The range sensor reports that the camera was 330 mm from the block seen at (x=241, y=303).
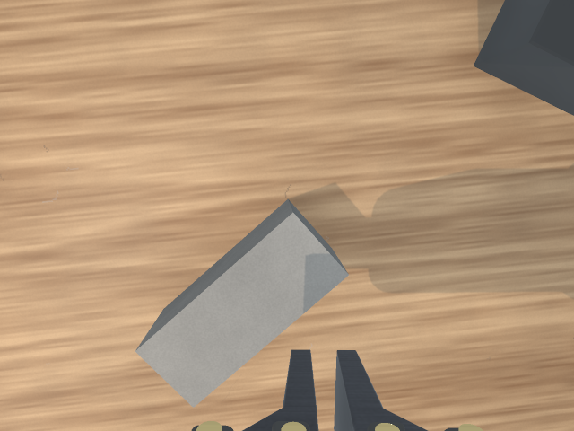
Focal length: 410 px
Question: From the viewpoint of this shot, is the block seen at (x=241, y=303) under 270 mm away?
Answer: No.

